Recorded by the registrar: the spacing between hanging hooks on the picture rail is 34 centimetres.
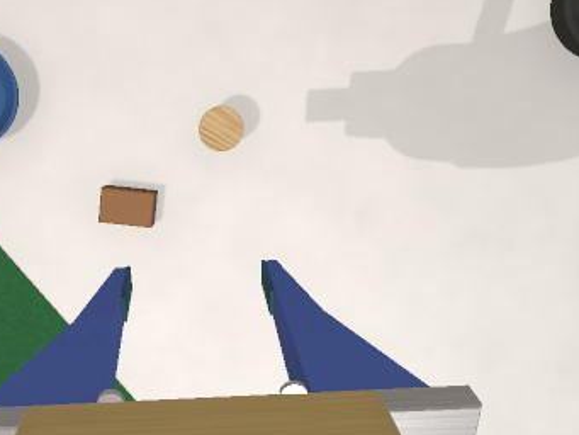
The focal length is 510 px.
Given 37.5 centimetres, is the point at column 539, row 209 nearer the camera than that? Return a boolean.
False

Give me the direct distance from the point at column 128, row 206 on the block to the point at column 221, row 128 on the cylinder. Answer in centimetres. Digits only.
10.3

